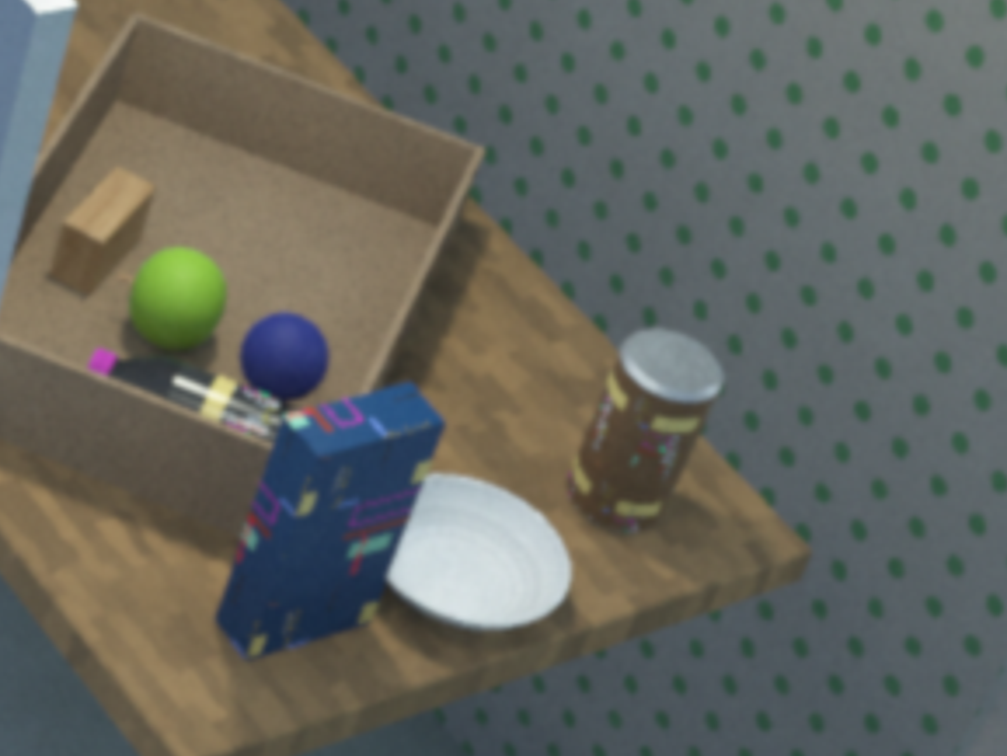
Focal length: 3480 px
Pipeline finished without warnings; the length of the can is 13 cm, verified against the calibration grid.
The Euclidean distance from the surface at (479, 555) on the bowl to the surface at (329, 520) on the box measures 19 cm.
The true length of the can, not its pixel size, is 13 cm.
